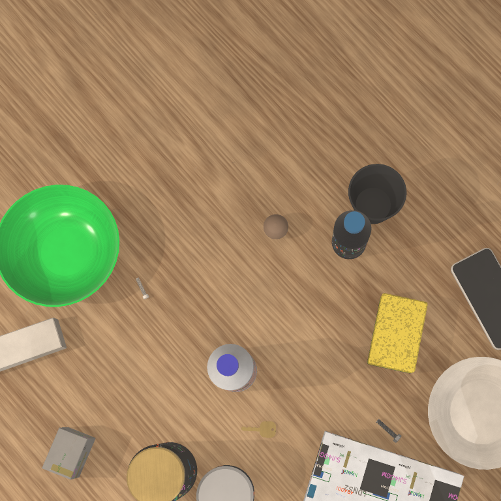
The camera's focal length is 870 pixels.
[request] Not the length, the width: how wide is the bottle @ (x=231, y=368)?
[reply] Approx. 7.4 cm
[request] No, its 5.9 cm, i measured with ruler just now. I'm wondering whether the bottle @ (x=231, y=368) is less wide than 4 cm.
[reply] No
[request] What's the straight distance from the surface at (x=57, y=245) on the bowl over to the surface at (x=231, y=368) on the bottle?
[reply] Approx. 30.9 cm
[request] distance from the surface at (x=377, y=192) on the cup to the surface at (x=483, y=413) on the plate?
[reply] Approx. 30.7 cm
